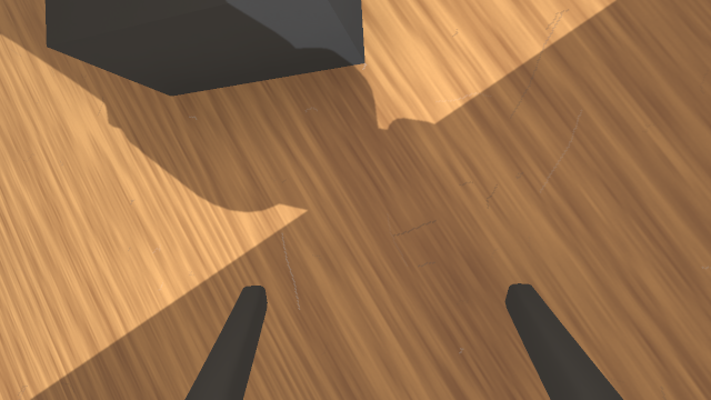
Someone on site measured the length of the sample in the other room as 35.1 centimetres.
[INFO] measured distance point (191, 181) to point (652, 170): 17 centimetres
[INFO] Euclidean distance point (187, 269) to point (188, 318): 2.1 centimetres
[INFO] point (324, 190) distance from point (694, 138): 12 centimetres
